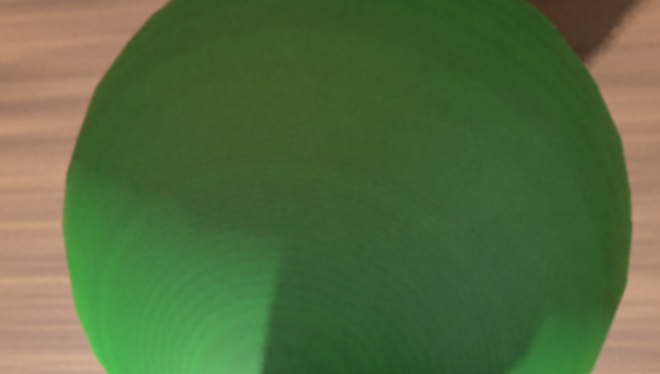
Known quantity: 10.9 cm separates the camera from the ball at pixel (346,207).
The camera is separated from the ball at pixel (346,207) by 10.9 cm.
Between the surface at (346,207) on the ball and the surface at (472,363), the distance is 2 cm.
